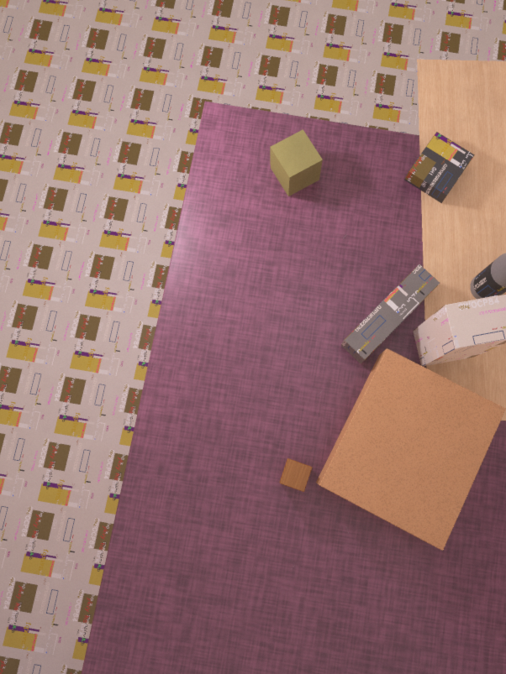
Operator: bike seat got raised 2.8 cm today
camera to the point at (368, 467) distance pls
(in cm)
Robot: 70.1 centimetres
